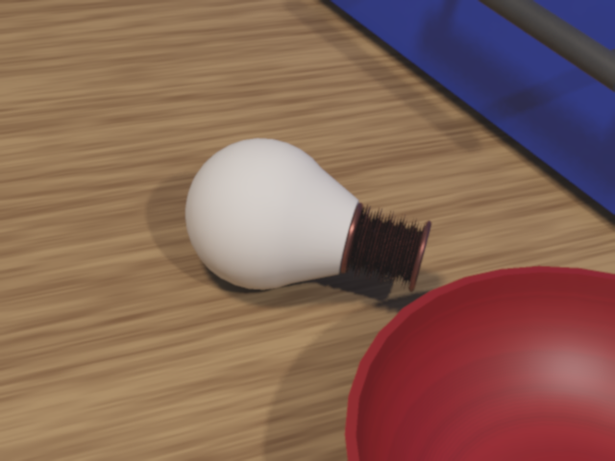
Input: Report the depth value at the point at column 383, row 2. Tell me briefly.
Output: Along the camera's viewing axis, the point at column 383, row 2 is 50.1cm out.
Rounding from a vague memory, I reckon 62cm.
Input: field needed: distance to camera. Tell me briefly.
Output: Along the camera's viewing axis, the point at column 383, row 2 is 50.1cm out.
